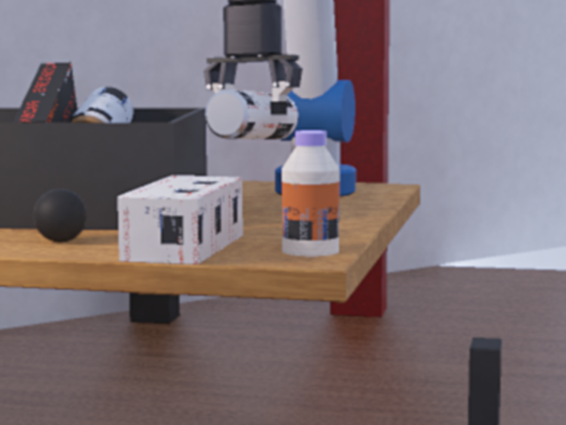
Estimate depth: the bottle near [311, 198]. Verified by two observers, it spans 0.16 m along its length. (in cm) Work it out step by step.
Physical size ≈ 16.0 cm (given)
Endpoints: (310, 131), (310, 254)
Size in the image = 254 − 131 = 123 px
Focal length ≈ 1330 px
Distance from the camera = focal length × physical size / size in the image = 1330 × 16.0 / 123 = 173.0 cm
